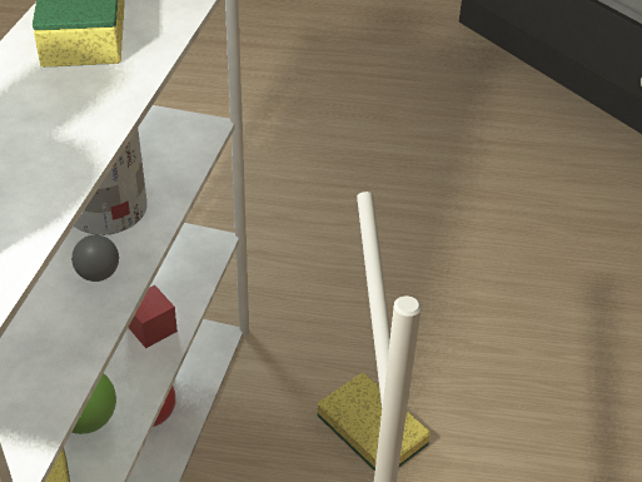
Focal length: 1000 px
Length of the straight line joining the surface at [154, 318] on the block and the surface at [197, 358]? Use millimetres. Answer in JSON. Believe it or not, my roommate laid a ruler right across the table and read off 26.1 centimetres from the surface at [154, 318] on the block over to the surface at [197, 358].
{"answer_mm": 261}
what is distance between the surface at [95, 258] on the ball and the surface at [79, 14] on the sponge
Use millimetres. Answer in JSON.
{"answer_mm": 227}
